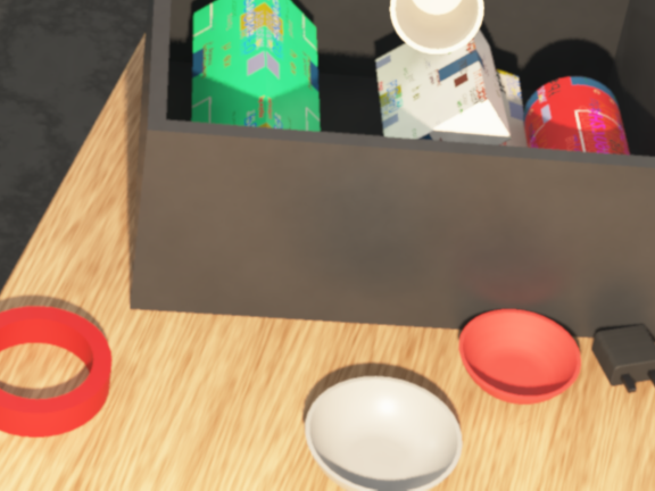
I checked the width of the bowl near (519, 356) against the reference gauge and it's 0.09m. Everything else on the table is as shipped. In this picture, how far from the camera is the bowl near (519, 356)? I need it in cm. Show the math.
True span = 9.0 cm (as stated)
Endpoints: (461, 356), (580, 356)
Span in the image = 580 - 461 = 119 px
Focal length ~ 2270 px
Distance from the camera = focal length * true span / span in the image = 2270 * 9.0 / 119 = 171.7 cm
